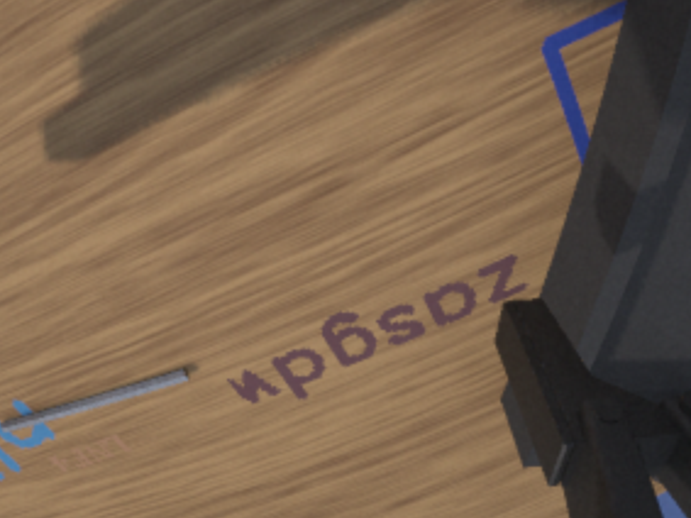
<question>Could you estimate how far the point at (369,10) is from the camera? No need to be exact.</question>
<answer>roughly 13 cm</answer>
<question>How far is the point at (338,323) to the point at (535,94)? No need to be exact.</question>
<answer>roughly 7 cm</answer>
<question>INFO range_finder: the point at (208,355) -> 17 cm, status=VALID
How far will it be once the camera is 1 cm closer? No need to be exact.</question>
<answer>16 cm</answer>
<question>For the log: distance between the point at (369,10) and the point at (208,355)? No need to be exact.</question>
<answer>roughly 8 cm</answer>
